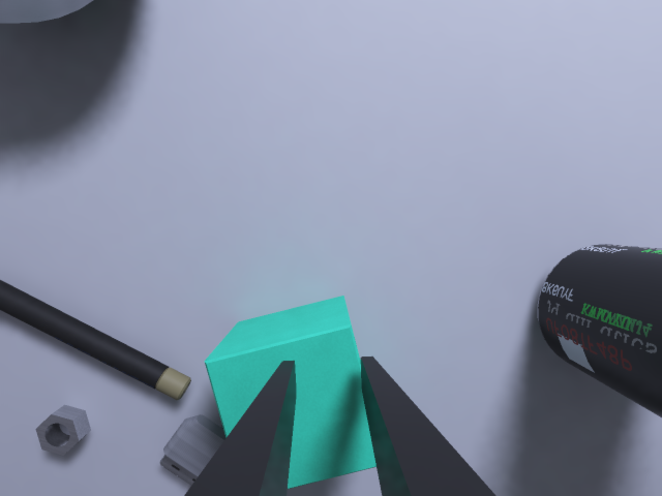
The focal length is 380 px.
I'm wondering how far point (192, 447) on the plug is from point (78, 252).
11.5 cm.
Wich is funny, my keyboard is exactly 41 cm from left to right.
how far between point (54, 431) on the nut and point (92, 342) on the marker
5.6 cm.
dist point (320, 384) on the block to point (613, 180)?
18.1 cm.
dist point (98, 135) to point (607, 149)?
25.8 cm.
